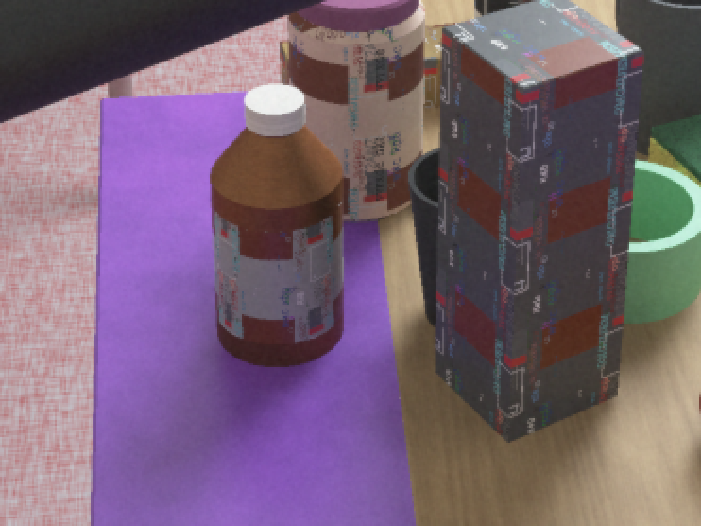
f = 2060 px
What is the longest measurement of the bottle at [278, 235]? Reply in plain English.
I'd say 15.1 centimetres.

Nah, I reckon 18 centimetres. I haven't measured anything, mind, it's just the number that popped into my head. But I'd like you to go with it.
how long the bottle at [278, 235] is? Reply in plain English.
That's around 15.1 centimetres.

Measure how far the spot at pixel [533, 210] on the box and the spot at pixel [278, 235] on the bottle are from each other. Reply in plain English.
It's about 14.8 centimetres.

